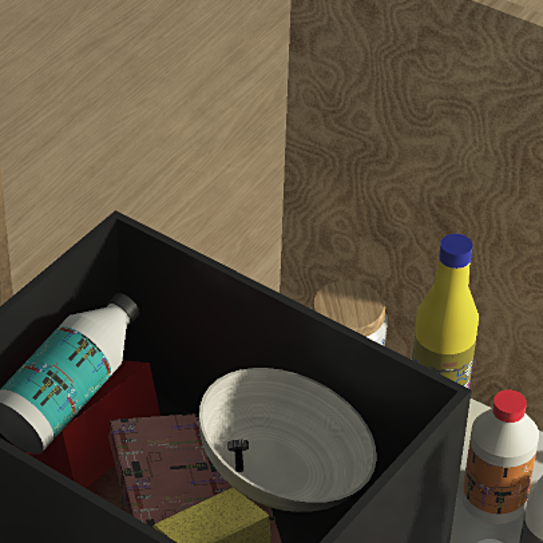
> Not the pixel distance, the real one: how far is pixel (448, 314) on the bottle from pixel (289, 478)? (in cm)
24
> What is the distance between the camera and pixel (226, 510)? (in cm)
166
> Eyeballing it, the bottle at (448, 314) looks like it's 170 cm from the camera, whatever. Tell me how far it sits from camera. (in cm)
186
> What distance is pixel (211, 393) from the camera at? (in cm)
175
